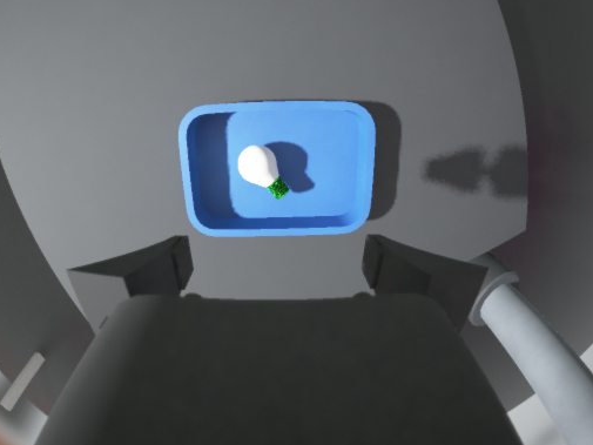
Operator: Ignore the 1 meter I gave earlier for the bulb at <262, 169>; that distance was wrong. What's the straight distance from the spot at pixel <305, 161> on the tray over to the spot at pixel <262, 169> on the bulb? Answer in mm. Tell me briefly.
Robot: Somewhere around 44 mm.
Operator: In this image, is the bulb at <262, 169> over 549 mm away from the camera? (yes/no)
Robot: no
